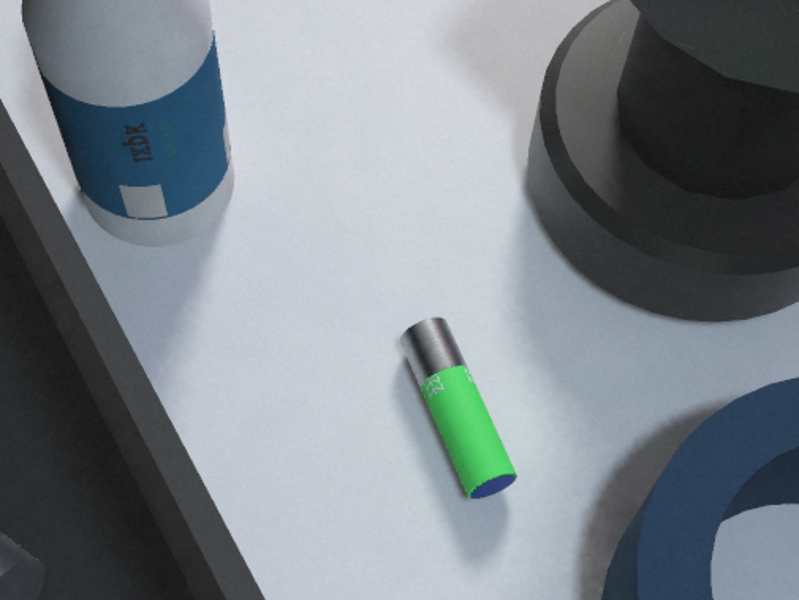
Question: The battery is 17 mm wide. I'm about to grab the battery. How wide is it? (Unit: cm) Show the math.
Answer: True size ≈ 1.7 cm, as given
No estimate is needed, so the answer is 1.7 cm.
